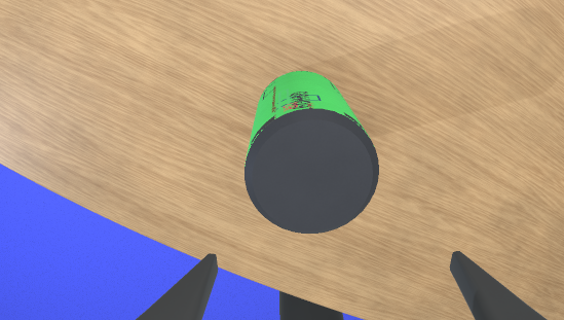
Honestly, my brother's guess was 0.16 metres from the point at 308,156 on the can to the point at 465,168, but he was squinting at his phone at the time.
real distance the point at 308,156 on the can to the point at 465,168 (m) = 0.197
